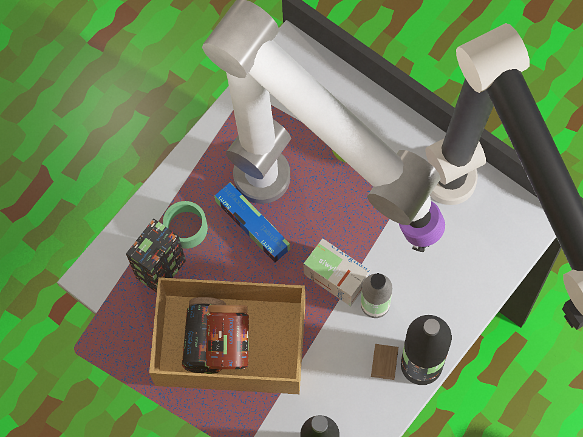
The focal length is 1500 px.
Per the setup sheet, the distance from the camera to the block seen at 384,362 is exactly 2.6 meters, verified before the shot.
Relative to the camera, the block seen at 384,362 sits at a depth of 2.6 meters.
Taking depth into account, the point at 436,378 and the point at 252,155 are 0.5 meters apart.
